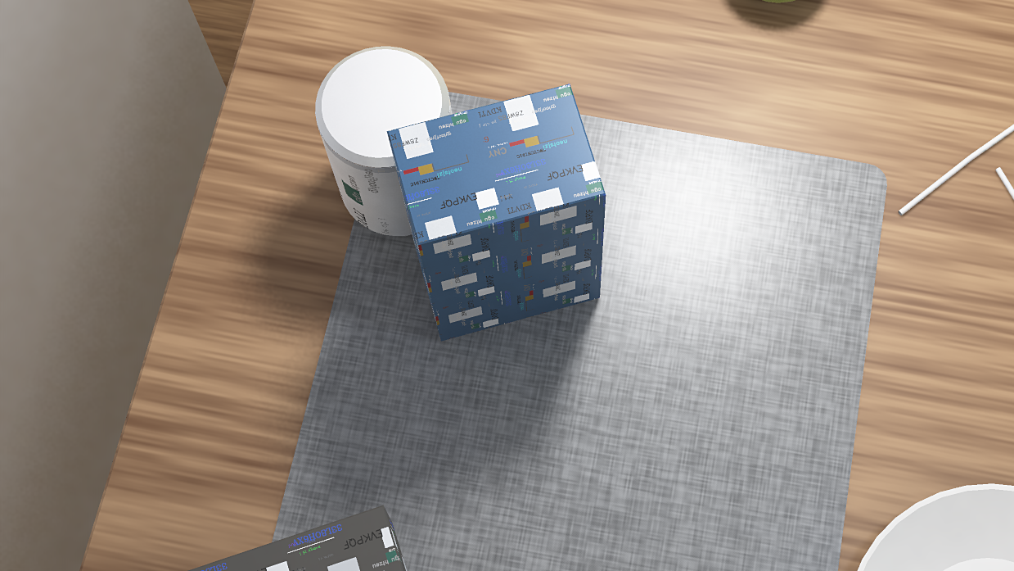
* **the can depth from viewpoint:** 0.871 m
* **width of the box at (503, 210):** 0.099 m
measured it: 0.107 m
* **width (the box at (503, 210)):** 0.107 m
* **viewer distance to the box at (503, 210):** 0.87 m
